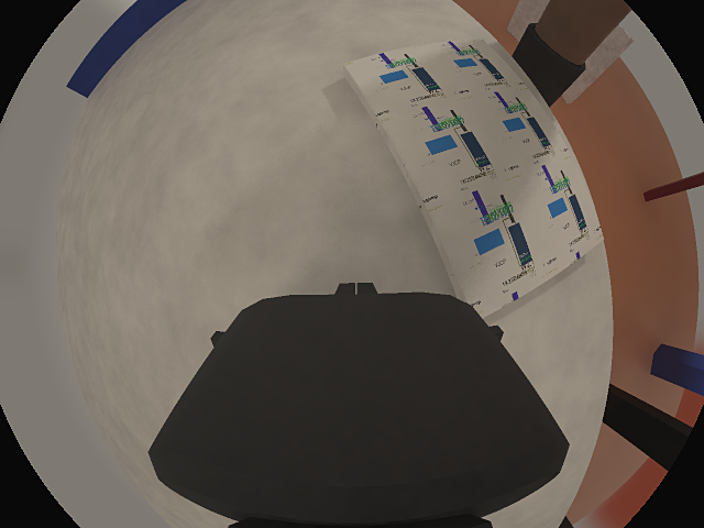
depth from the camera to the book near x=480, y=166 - 13 cm
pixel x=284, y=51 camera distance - 16.8 cm
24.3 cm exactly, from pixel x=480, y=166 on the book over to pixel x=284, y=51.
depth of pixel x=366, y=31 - 17 cm
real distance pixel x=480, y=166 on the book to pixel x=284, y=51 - 24.3 cm
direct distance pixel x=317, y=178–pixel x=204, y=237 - 11.6 cm
